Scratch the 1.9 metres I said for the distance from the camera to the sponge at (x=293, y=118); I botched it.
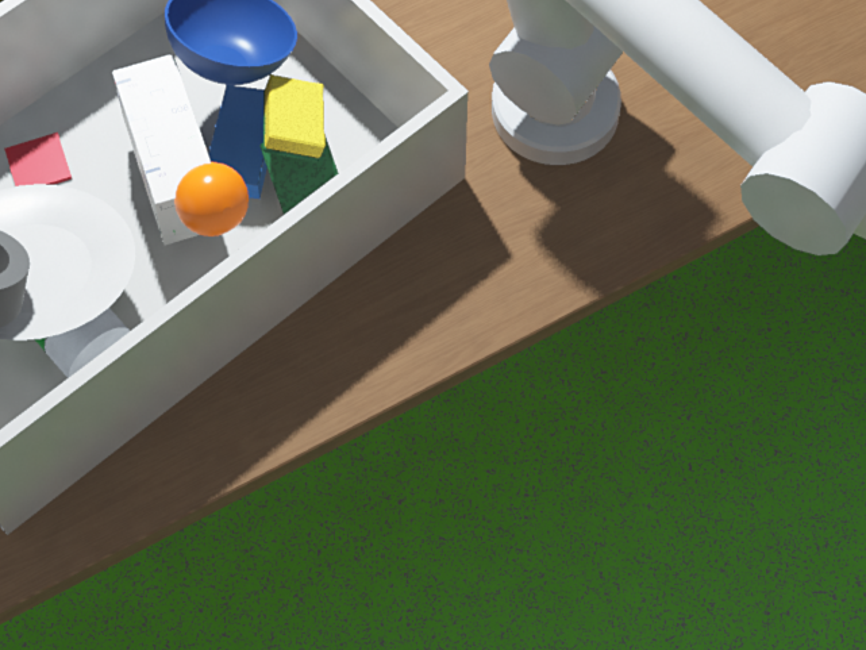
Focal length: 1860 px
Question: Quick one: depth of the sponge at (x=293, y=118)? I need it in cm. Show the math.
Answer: Actual span ≈ 6.2 cm
Endpoints: (264, 118), (323, 118)
Apparent span = 323 - 264 = 59 px
Depth = focal length × actual span / apparent span = 1860 × 6.2 / 59 = 195.5 cm
